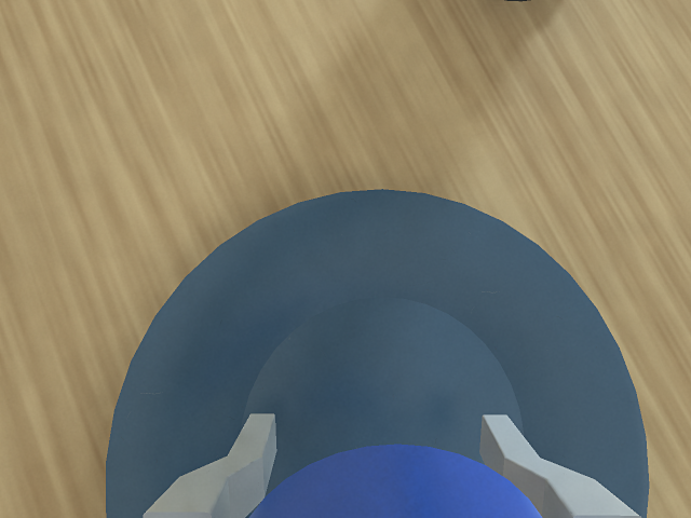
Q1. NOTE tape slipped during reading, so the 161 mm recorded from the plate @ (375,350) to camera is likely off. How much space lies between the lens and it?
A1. 179 mm.

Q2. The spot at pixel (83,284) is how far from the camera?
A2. 176 mm.

